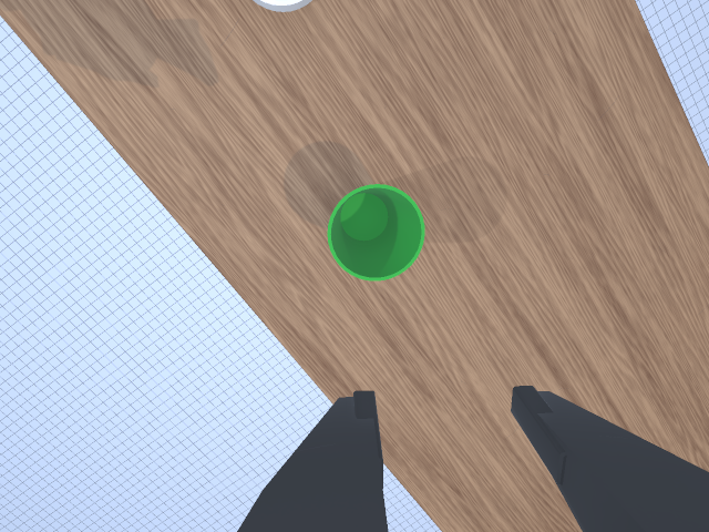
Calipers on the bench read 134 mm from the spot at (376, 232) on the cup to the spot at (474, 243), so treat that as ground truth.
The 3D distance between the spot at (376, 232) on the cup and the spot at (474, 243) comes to 134 mm.
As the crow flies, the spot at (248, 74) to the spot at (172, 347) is 1407 mm.
